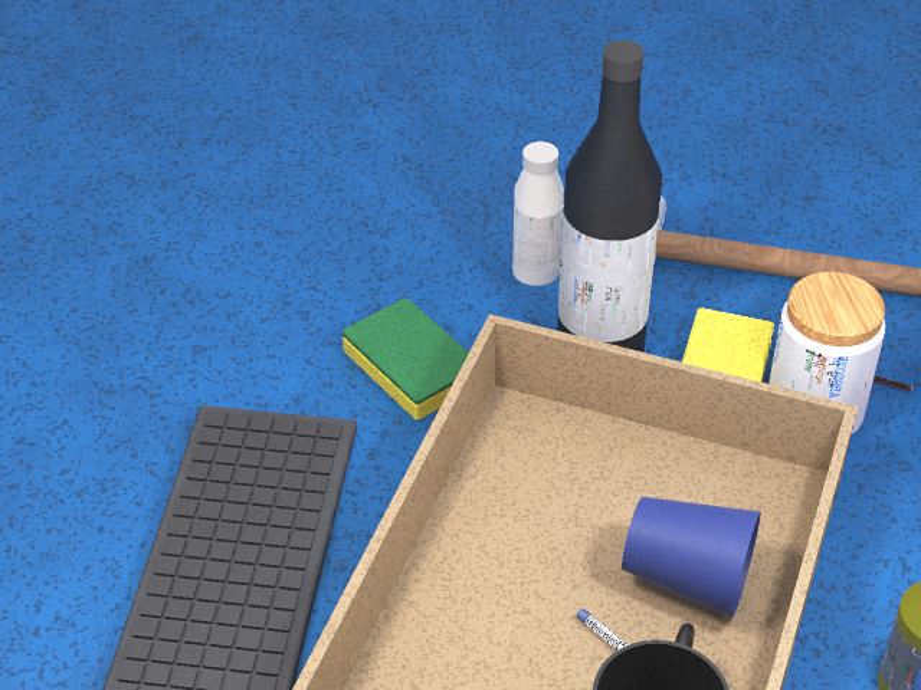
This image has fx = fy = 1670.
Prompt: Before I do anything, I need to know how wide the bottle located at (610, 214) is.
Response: About 0.075 metres across.

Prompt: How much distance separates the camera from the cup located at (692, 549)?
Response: Maybe 1.184 metres.

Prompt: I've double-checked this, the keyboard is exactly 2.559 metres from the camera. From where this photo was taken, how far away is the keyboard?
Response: It's 2.559 metres away.

